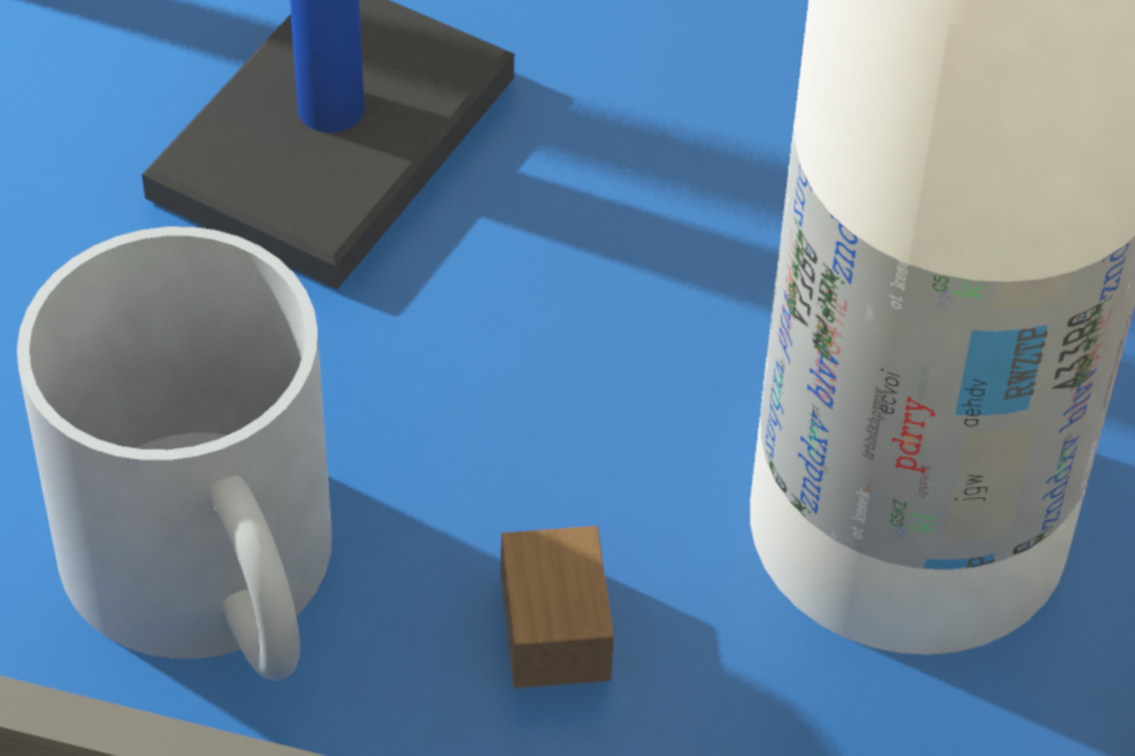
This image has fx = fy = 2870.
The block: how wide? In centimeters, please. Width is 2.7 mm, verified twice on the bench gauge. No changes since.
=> That 2.7 mm doesn't fit this picture. I'd estimate 2.7 cm.
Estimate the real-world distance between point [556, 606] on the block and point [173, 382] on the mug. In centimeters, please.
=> 12.7 cm
